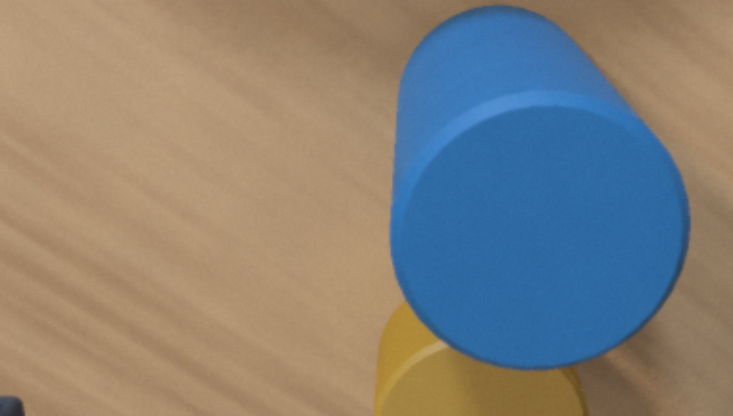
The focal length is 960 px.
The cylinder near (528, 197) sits 106 millimeters from the camera.
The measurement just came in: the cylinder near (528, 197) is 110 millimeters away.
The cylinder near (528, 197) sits 110 millimeters from the camera.
